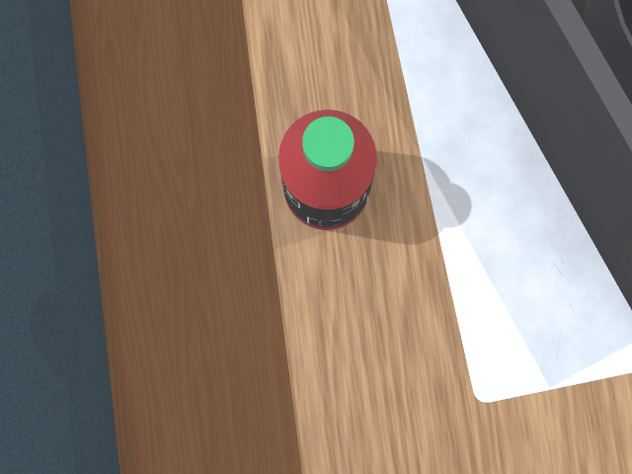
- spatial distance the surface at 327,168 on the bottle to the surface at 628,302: 26.3 cm.
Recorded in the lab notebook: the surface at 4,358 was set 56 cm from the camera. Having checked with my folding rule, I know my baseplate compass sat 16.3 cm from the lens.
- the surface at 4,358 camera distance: 56 cm.
